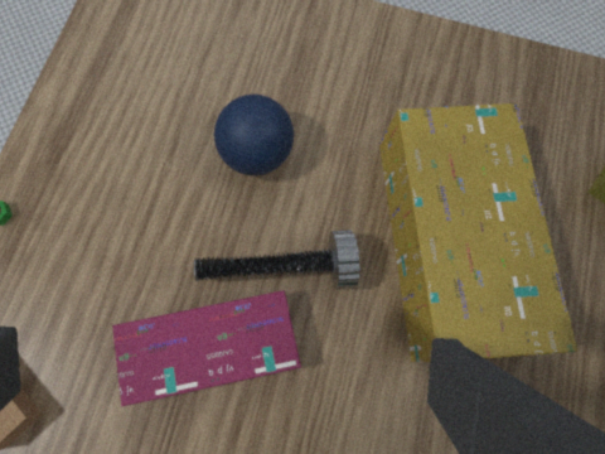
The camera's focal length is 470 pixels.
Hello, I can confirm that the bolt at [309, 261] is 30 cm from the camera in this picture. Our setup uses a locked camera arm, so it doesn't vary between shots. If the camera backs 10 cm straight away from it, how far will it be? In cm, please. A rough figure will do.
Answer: That would be 40 cm.
